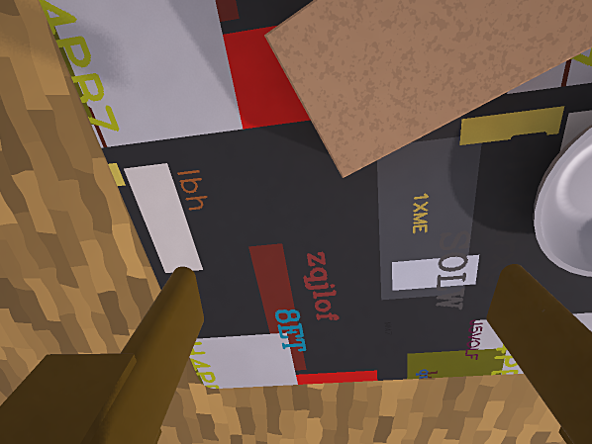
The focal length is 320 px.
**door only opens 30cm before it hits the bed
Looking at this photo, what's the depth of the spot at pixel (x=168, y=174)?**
Roughly 17.9cm

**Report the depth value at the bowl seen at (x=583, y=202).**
Roughly 16.5cm

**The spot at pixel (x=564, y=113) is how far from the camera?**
Roughly 15.1cm

